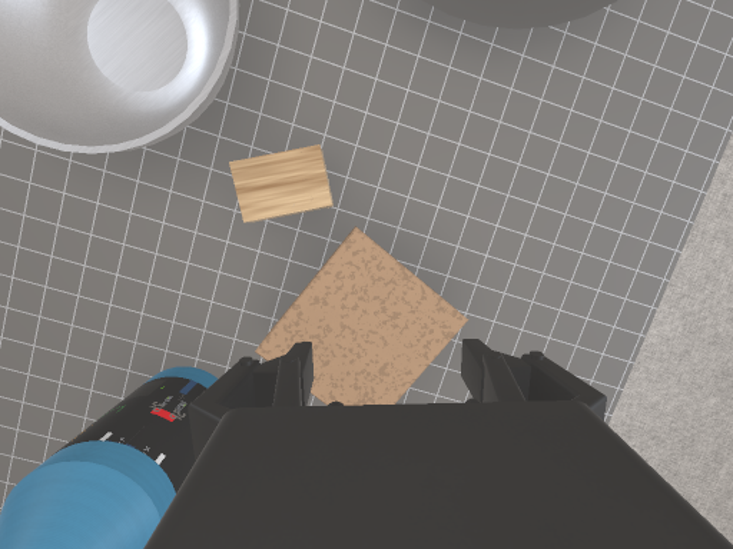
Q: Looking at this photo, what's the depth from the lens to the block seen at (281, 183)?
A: 192 mm
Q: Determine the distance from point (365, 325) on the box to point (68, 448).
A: 132 mm
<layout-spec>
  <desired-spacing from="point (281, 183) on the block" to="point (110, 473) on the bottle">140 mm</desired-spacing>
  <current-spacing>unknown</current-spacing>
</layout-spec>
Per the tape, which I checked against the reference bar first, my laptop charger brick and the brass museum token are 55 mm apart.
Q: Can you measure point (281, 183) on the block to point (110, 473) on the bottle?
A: 142 mm
